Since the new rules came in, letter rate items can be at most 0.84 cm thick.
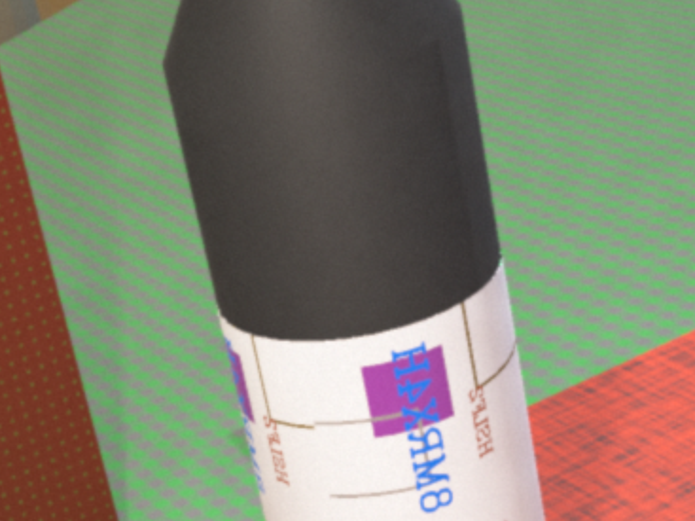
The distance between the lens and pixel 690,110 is 340 cm.
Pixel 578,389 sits 86 cm from the camera.
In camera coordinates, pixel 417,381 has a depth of 58 cm.
